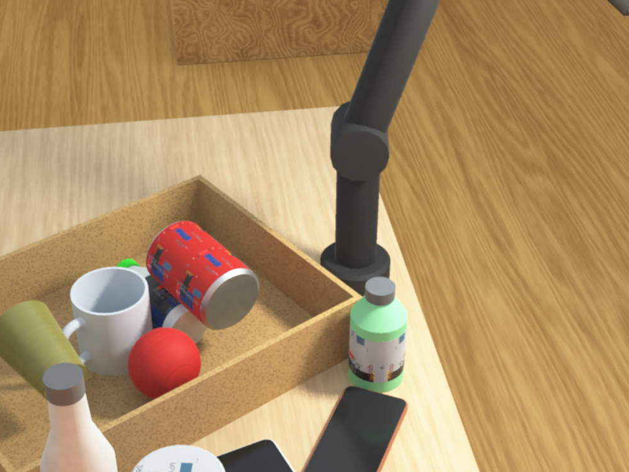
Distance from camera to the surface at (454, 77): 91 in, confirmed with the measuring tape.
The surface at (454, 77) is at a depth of 91 in.
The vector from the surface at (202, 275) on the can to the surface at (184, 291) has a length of 0.9 in.
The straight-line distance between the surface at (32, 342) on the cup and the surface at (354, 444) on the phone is 9.8 in.
